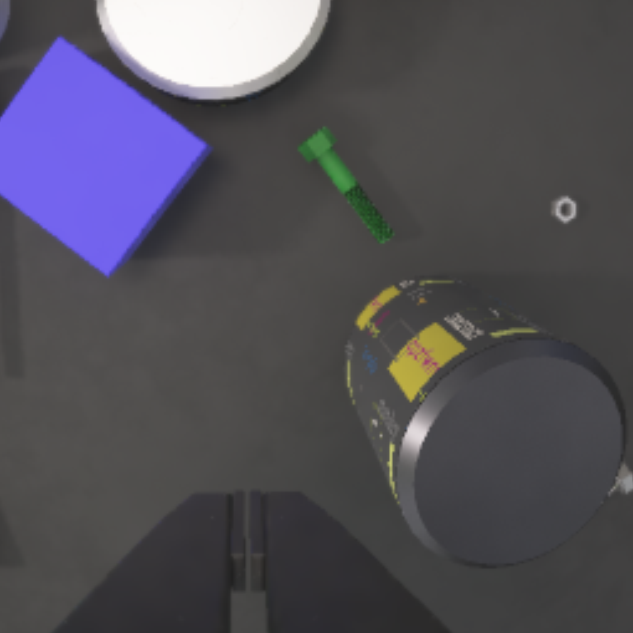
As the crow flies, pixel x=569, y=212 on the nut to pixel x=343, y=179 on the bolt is 4.1 inches.
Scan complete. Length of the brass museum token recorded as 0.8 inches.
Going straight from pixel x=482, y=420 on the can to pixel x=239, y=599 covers 7.5 inches.
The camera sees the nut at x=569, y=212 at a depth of 10.9 inches.
